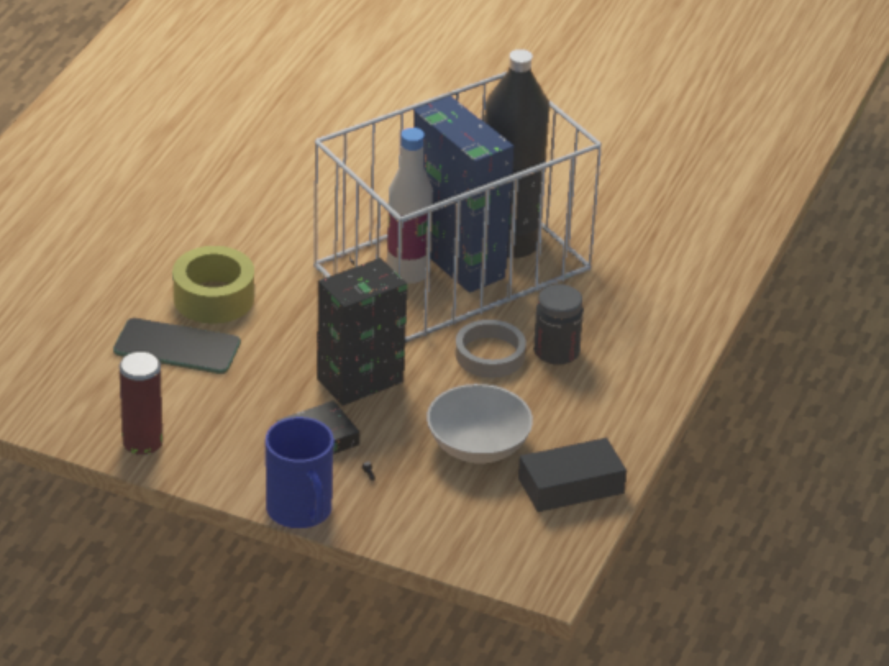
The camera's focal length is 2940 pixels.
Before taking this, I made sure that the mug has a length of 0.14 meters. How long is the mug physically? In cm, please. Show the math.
Physical size ≈ 14.0 cm (your figure)
Answer: 14.0 cm
